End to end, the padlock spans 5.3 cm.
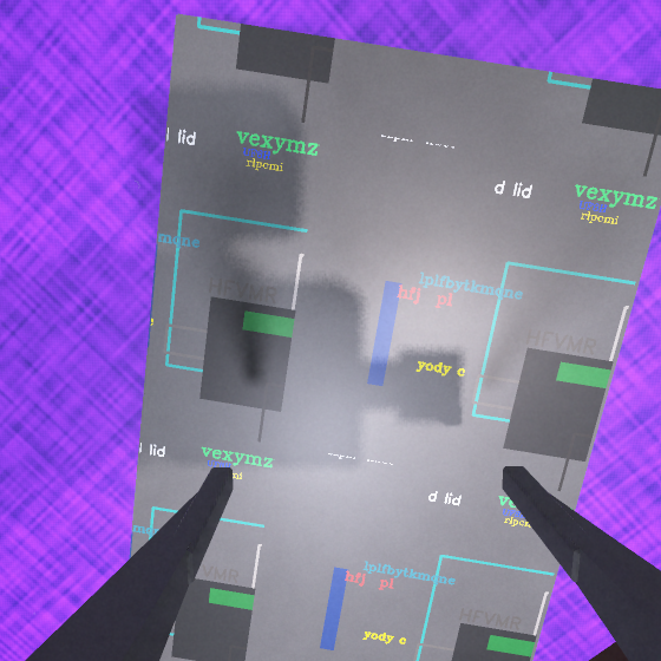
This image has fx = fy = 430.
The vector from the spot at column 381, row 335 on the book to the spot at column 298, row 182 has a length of 6.1 cm.
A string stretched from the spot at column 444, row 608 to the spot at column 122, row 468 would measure 14.2 cm.
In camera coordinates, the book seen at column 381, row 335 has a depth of 15.6 cm.
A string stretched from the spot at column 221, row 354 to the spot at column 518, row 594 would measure 14.9 cm.
